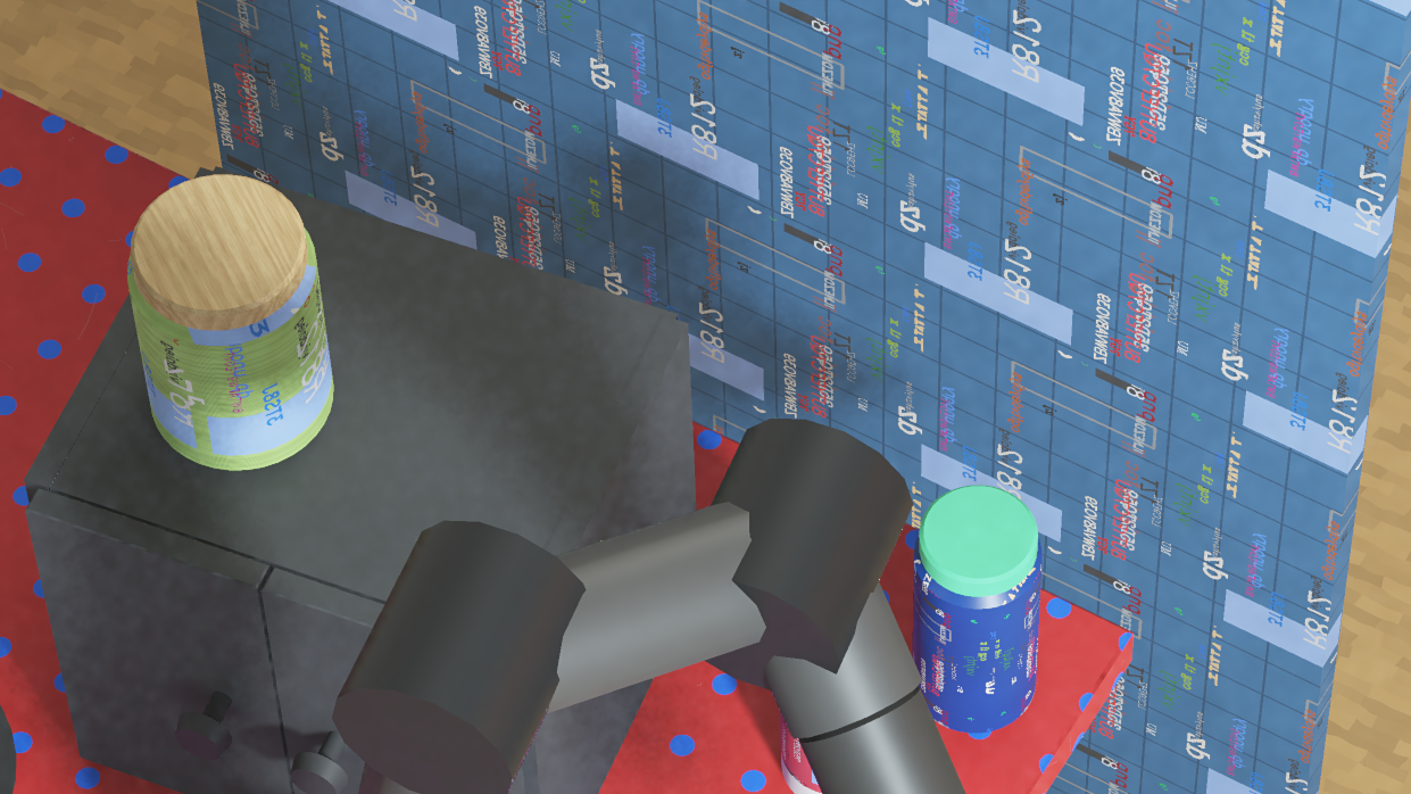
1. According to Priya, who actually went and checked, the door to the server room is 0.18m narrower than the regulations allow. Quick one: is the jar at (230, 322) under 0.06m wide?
no
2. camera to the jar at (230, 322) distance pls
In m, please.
Looks like 2.52m.
